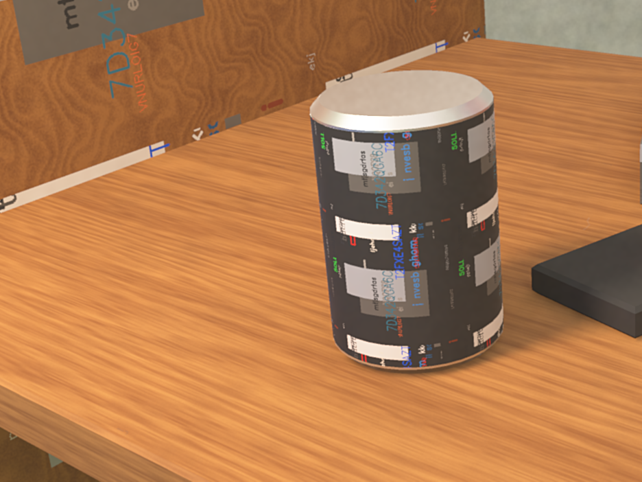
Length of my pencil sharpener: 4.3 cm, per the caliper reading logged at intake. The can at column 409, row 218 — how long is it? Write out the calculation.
Distance from the camera ≈ 49.9 cm
Opposite edges: (400, 71), (414, 372)
Apparent span = sqrt((414 - 400)^2 + (372 - 71)^2) = 301 px
Focal length ≈ 1210 px
Real span = distance from the camera * apparent span / focal length = 49.9 * 301 / 1210 = 12.4 cm
